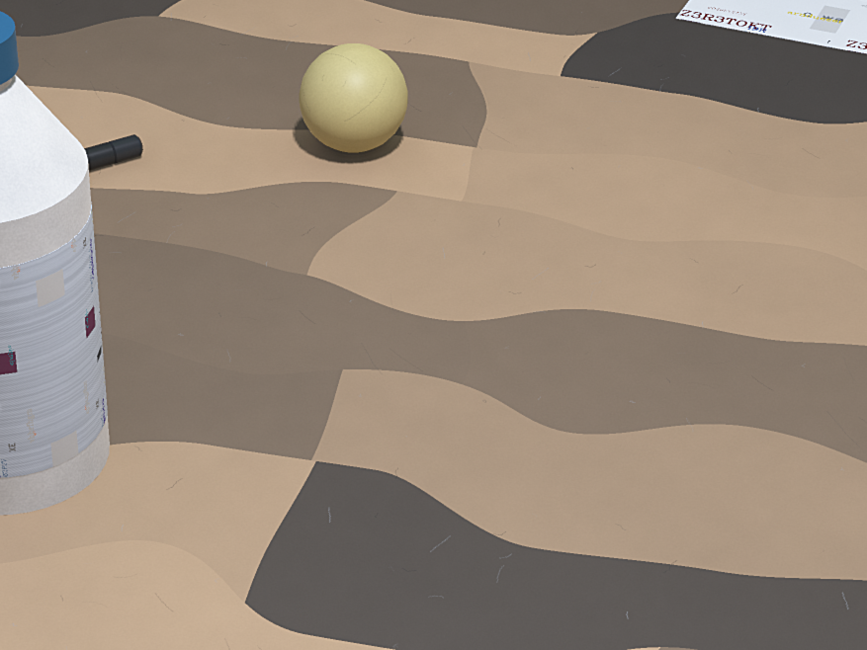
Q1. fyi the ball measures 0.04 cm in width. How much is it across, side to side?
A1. 0.04 cm can't be right. It looks like about 0.04 m.

